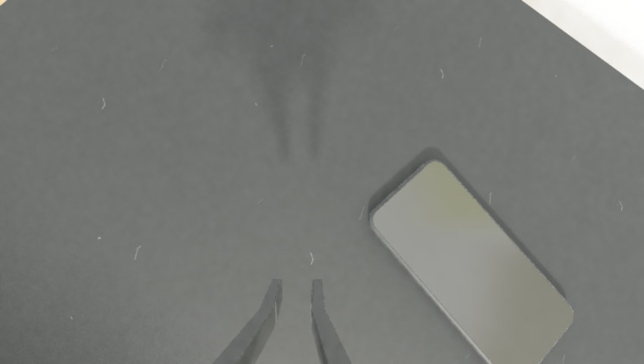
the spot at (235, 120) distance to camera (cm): 24
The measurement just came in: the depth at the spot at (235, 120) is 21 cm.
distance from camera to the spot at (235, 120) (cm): 21
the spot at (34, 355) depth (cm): 17
